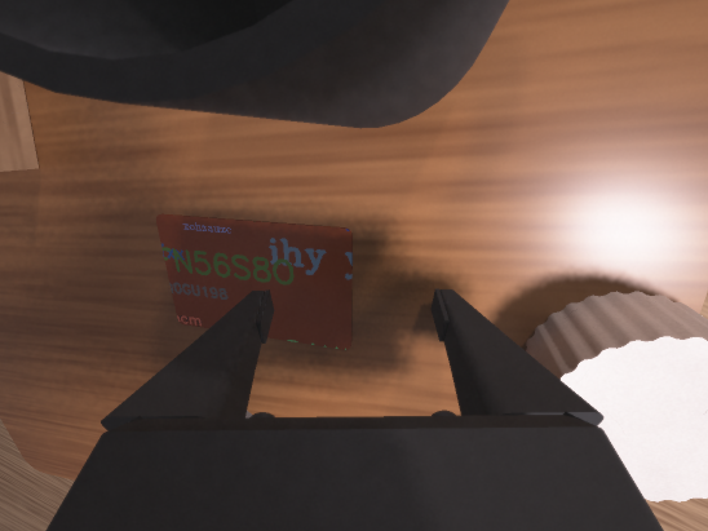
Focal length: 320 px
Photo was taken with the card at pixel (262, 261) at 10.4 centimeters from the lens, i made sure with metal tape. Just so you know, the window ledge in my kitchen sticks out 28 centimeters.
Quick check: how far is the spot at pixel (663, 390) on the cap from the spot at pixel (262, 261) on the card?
Straight line: 10.6 centimeters.
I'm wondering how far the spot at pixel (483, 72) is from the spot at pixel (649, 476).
It comes to 10.3 centimeters.
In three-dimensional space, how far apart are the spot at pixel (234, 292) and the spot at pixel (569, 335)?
Straight line: 10 centimeters.
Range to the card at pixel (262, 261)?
That's given as 10.4 centimeters.
